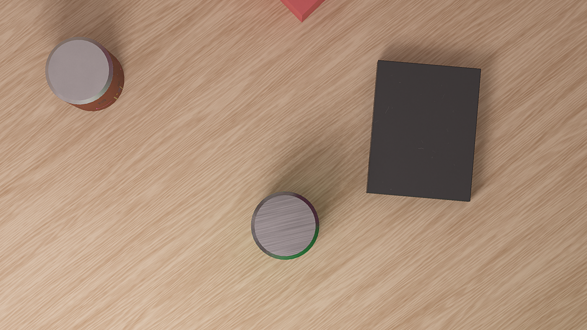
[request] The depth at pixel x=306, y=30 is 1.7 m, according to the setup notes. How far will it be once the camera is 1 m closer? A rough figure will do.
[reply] 0.7 m
